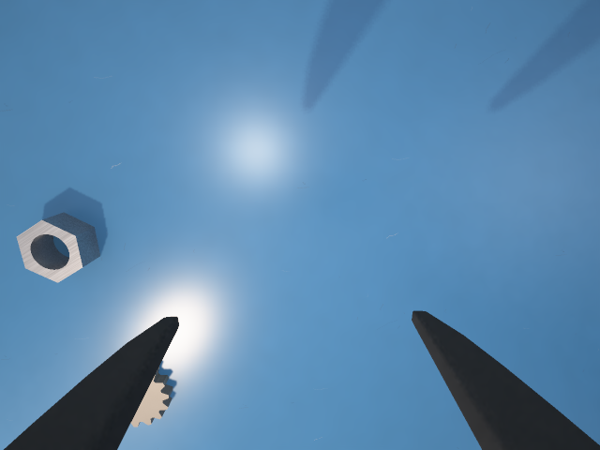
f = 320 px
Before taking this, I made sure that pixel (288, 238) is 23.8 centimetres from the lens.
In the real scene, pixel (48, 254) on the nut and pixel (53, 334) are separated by 7.6 centimetres, point to point.
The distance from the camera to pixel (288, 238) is 23.8 centimetres.
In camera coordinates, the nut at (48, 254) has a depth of 23 centimetres.
